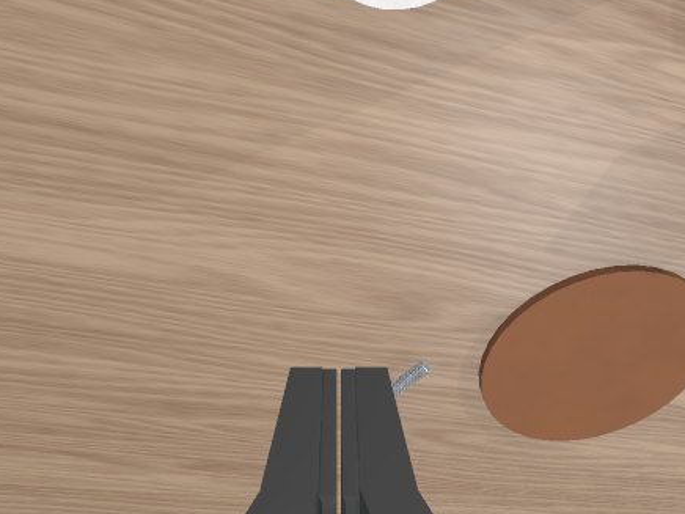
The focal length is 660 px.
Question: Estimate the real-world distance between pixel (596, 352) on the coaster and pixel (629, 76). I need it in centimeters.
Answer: 12.3 cm.

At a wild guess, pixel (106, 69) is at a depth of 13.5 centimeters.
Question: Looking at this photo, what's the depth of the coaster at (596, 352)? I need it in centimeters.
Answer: 28.2 cm.

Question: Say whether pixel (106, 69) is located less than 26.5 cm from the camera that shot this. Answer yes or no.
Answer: Yes.

